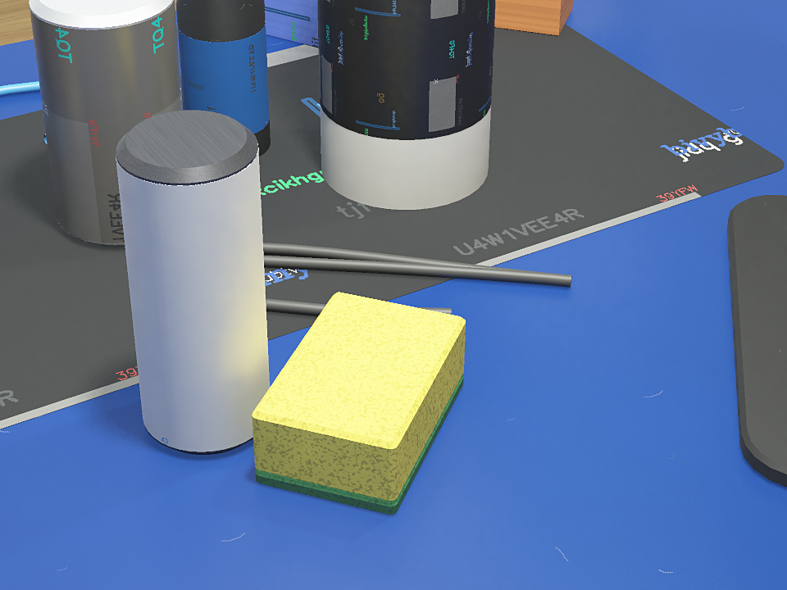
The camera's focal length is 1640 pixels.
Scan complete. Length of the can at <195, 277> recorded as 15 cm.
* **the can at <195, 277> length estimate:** 15 cm
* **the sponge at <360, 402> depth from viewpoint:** 69 cm
